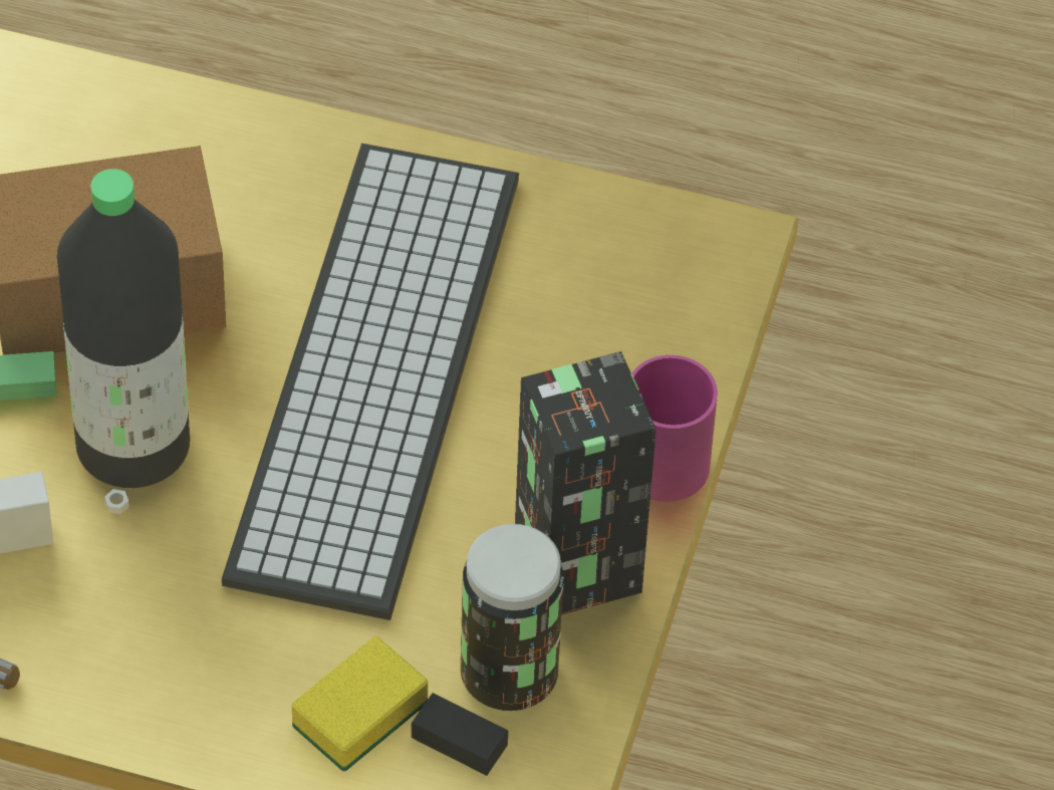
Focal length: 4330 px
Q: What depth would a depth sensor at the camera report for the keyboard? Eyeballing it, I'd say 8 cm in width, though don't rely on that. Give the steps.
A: Real size: about 13.1 cm
Endpoints: (293, 356), (453, 403)
Apparent size = sqrt((453 - 293)^2 + (403 - 356)^2) = 167 px
Depth = focal length * real size / apparent size = 4330 * 13.1 / 167 = 339.7 cm
